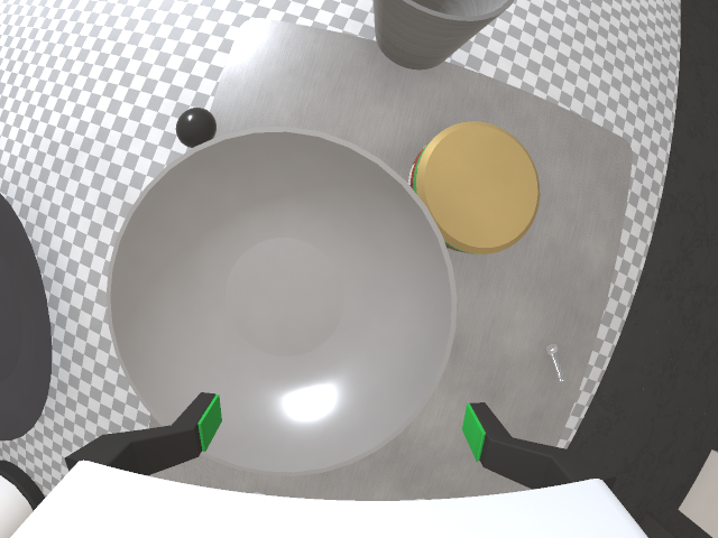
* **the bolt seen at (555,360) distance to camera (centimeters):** 27
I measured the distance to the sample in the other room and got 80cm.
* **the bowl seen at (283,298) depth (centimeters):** 26
